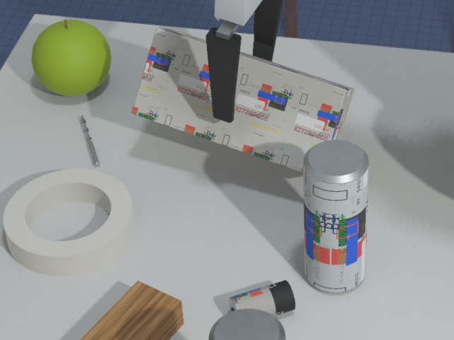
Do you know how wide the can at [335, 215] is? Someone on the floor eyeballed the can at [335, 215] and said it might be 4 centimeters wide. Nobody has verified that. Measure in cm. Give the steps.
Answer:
Distance from the camera ≈ 101.5 cm
Endpoints: (303, 216), (366, 216)
Apparent size = 366 − 303 = 63 px
Focal length ≈ 1240 px
Actual size = distance from the camera × apparent size / focal length = 101.5 × 63 / 1240 = 5.2 cm
